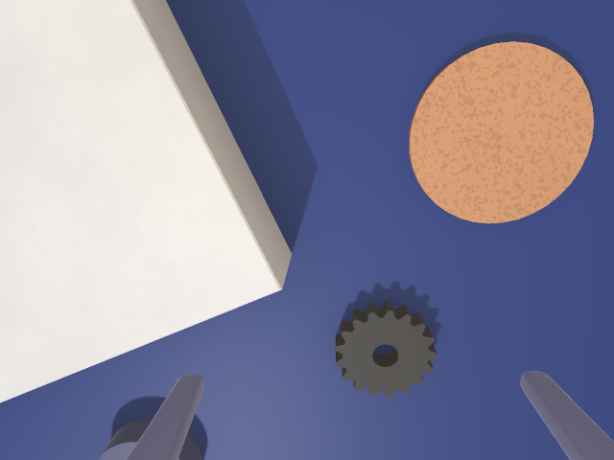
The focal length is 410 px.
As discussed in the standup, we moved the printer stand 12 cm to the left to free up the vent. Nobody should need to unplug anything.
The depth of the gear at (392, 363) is 23.3 cm.
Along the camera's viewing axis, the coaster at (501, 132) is 20 cm out.
